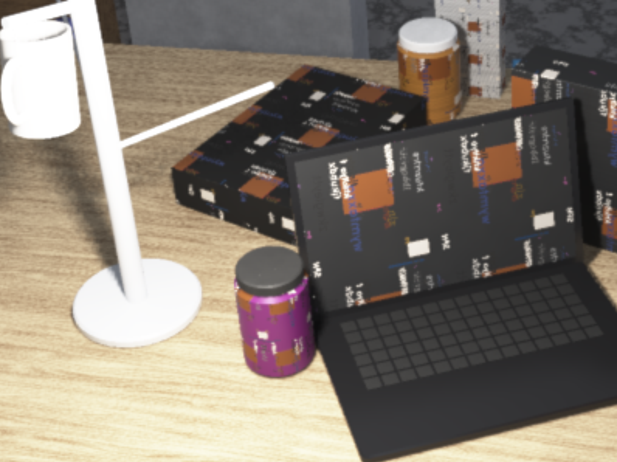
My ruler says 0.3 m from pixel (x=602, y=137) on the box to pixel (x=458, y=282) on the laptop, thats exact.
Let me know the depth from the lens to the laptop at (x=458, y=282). 2 m
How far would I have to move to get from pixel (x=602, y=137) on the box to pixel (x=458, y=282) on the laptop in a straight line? 0.3 m
